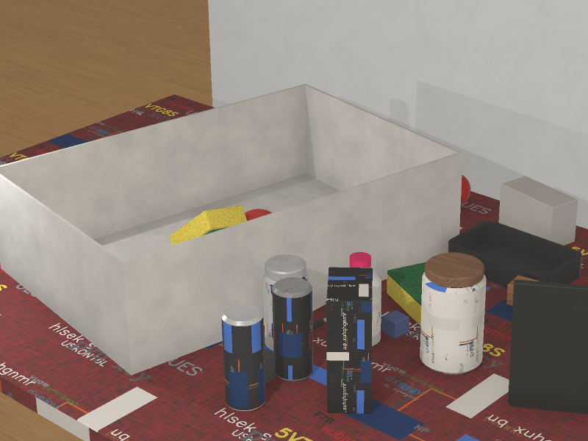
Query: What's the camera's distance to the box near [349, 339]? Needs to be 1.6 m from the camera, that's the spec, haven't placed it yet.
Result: ~1.73 m
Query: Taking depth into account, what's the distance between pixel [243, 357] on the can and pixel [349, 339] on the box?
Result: ~0.14 m
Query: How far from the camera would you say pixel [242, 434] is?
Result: ~1.74 m
